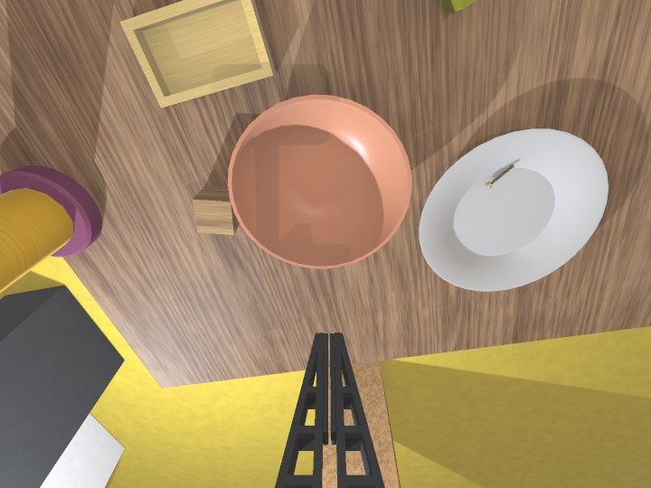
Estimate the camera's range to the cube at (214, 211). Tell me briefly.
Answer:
Estimated at 27.8 cm.
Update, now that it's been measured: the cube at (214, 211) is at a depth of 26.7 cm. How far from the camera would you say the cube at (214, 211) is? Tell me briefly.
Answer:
Depth: 26.7 cm.
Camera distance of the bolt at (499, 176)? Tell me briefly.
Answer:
27 cm from the camera.
